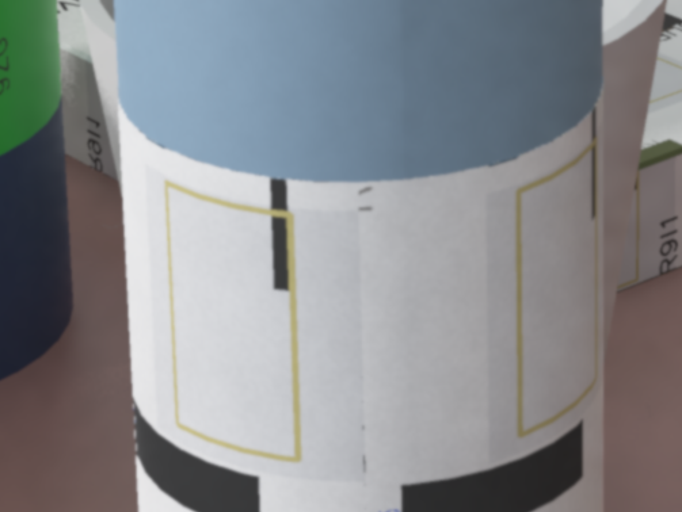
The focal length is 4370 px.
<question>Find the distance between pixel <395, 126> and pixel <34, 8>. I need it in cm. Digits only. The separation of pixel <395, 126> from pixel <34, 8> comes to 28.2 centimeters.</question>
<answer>28.2</answer>
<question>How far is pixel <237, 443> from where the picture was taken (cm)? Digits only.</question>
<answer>72.6</answer>
